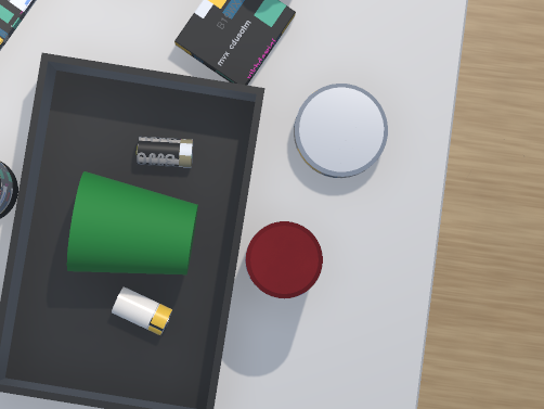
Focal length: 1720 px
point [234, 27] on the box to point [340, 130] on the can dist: 0.4 ft.
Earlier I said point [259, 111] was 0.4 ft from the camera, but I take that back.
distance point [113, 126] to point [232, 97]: 0.4 ft.
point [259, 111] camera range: 5 ft.
